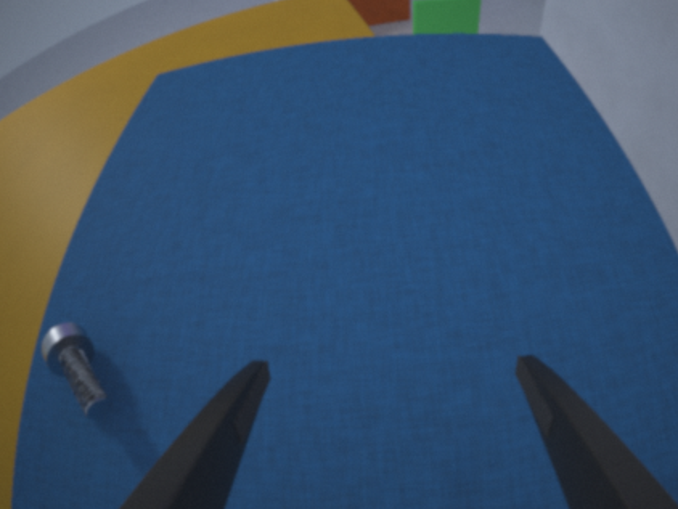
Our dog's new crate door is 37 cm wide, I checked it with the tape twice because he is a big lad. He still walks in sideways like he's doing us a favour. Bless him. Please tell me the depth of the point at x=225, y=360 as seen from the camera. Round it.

roughly 19 cm

